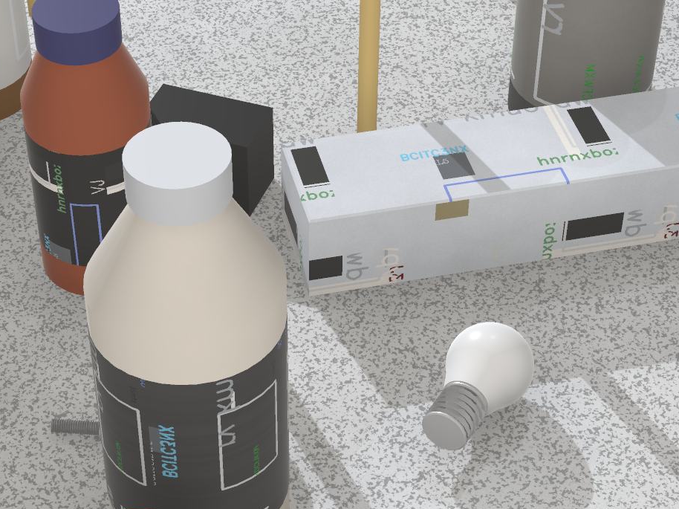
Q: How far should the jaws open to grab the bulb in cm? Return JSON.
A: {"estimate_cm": 2.6}
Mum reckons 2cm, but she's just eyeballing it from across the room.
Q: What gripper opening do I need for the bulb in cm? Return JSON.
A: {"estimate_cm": 2.6}
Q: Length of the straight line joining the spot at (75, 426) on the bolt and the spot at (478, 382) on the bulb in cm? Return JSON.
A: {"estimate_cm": 13.8}
